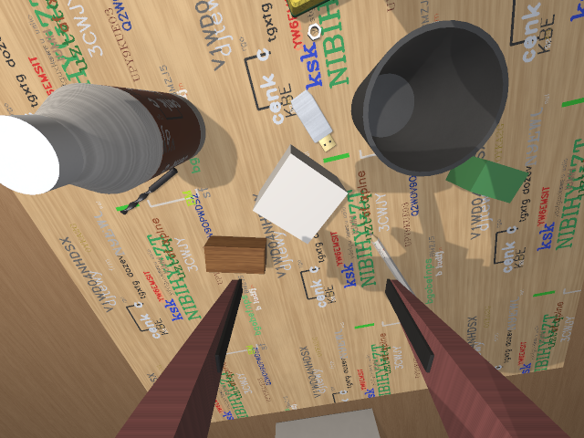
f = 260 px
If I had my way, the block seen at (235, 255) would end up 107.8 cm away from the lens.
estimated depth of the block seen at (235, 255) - 25.9 cm
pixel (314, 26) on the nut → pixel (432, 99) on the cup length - 10.7 cm
